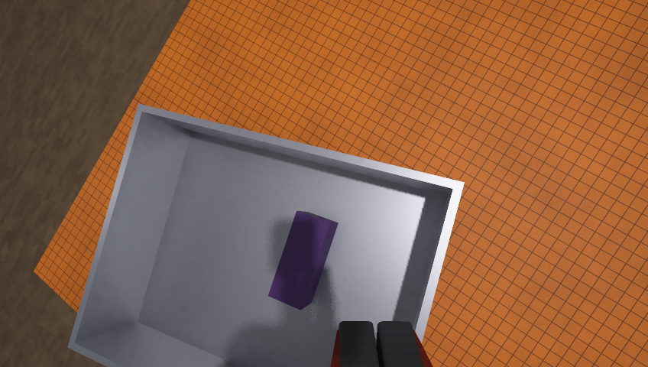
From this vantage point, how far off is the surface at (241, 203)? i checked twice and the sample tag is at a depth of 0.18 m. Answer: 0.39 m
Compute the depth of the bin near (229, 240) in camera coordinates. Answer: 0.39 m
